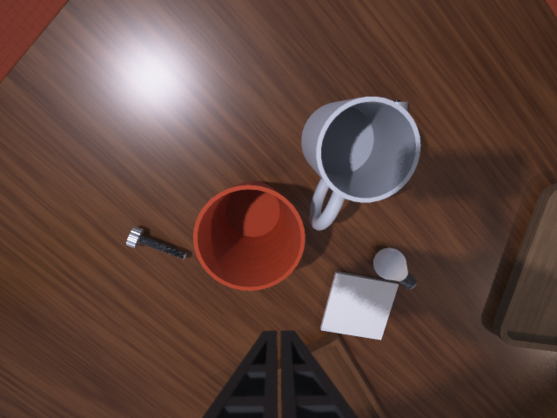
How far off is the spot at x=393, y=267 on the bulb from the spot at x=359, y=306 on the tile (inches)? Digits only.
2.5
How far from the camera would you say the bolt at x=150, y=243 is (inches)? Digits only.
12.9
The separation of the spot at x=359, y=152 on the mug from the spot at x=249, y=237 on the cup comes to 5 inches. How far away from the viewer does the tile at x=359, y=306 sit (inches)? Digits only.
14.2
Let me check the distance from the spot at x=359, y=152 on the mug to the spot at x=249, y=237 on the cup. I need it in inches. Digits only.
5
